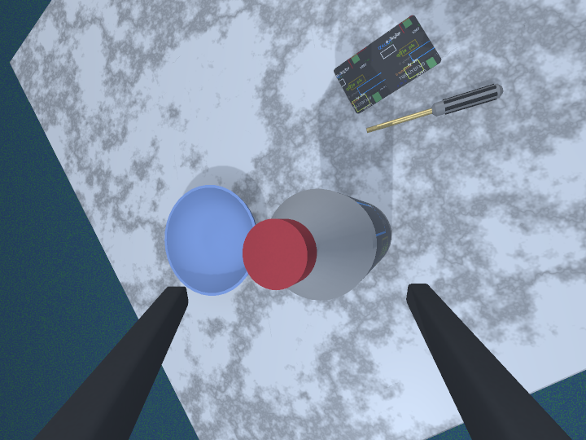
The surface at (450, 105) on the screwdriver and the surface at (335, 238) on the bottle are 0.195 metres apart.
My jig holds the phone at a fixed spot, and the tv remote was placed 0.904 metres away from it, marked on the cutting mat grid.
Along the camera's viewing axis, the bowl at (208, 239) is 0.375 metres out.
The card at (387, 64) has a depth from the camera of 0.305 metres.
